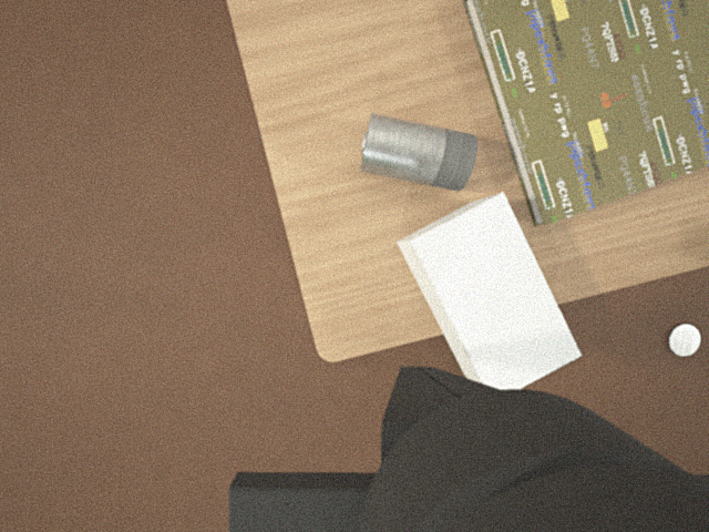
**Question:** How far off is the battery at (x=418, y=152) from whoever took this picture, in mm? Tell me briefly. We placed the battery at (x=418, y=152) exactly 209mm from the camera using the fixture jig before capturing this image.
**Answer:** Relative to the camera, the battery at (x=418, y=152) sits at a depth of 209mm.

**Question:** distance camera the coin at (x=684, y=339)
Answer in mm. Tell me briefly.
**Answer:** The distance between the lens and the coin at (x=684, y=339) is 262mm.

